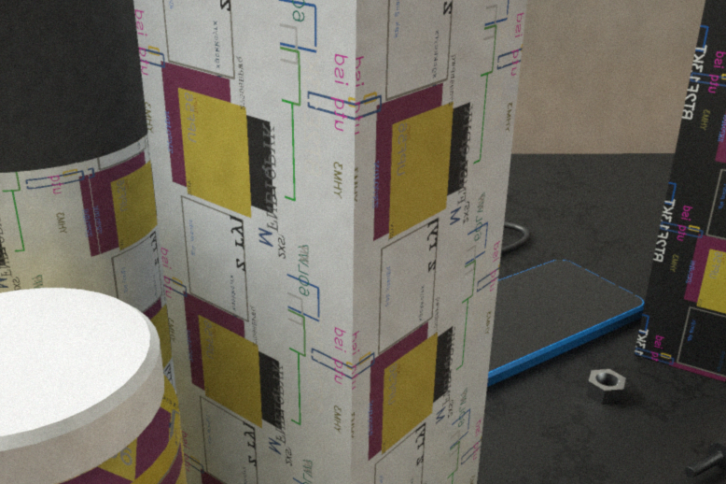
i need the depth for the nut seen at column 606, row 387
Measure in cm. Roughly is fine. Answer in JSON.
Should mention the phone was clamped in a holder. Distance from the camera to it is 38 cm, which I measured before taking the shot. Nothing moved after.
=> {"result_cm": 38}
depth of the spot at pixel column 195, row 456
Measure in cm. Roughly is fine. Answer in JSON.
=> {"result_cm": 26}
